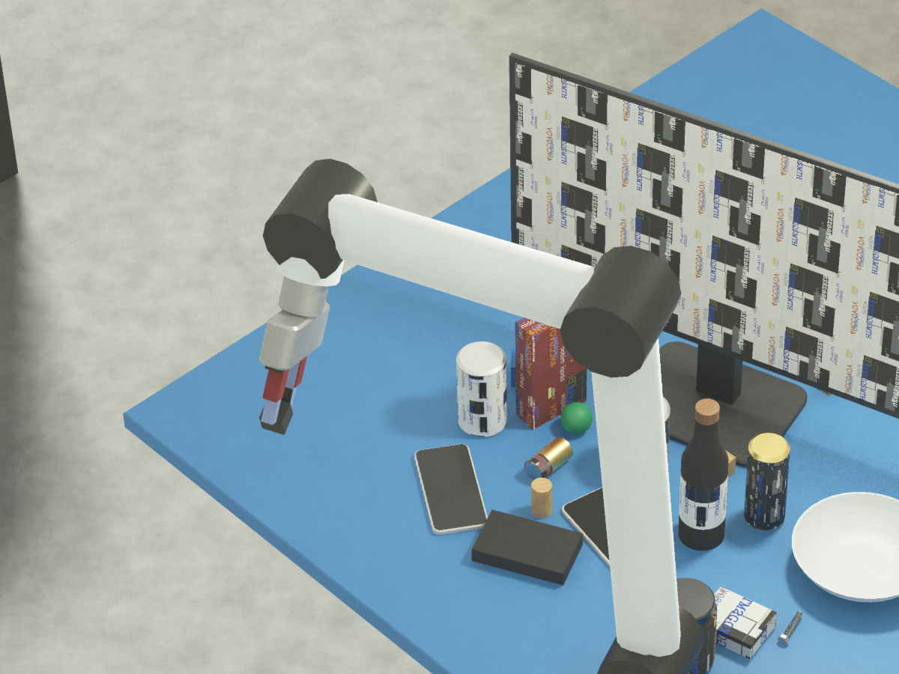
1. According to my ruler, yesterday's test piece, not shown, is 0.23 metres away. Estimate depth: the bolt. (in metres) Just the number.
3.92
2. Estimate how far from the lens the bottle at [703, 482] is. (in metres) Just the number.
3.95
